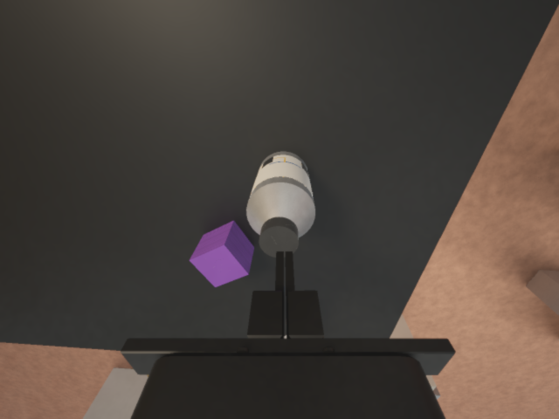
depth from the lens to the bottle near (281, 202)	18 centimetres.
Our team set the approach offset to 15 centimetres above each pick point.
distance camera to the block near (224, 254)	29 centimetres.
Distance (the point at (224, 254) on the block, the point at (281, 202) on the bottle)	14 centimetres.
